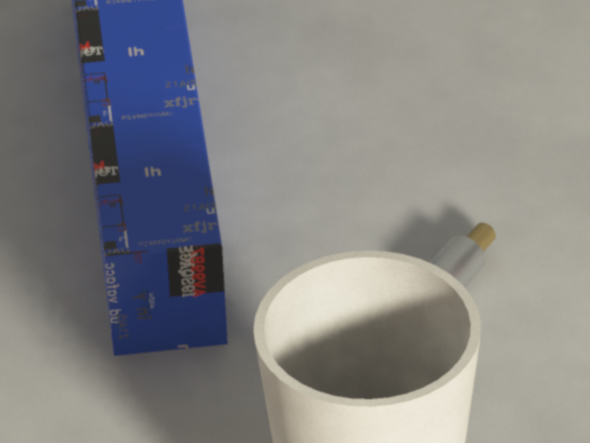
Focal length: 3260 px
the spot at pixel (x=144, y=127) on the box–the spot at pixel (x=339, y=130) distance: 9.6 cm.
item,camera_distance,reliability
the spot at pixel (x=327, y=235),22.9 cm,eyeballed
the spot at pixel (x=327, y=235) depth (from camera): 114 cm.
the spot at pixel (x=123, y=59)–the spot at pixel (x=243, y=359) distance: 12.2 cm.
